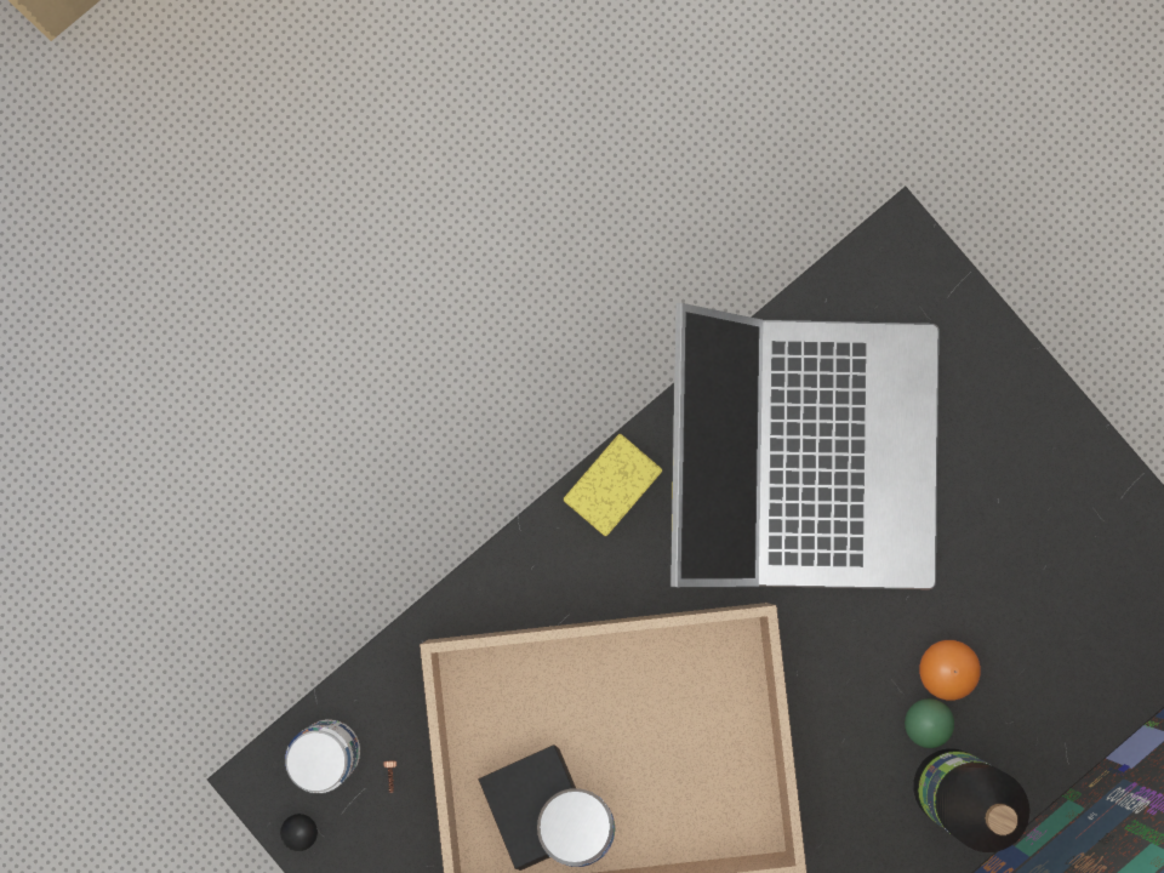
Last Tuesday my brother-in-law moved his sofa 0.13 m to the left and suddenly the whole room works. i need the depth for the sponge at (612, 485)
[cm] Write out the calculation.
Actual size ≈ 10.0 cm
Edge pixels: (584, 517), (640, 452)
Apparent size = √((640 - 584)² + (517 - 452)²) = 86 px
Focal length ≈ 2170 px
Depth = focal length × actual size / apparent size = 2170 × 10.0 / 86 = 252.3 cm
